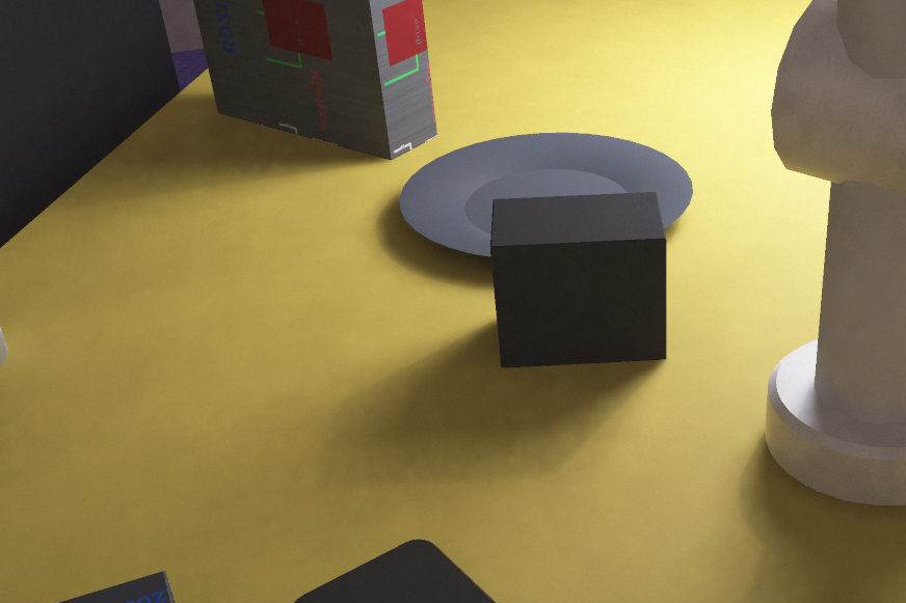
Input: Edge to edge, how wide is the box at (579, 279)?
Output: About 9.2 cm.
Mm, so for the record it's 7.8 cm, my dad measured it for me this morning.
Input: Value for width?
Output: 7.8 cm.
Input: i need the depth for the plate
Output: About 75.2 cm.
